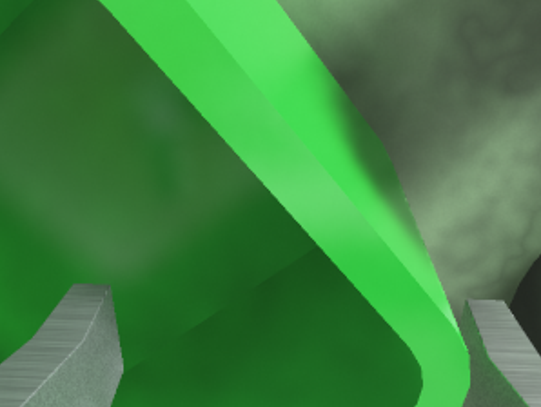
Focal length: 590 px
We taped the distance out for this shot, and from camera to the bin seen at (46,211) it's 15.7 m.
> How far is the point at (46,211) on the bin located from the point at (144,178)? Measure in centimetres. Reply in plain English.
I get 2.9 centimeters.
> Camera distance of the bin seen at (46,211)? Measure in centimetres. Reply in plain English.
It looks closer to 15.7 centimeters, so I'd double-check that 15.7 m.
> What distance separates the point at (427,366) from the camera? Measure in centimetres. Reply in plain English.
Roughly 8.9 centimeters from the viewpoint.
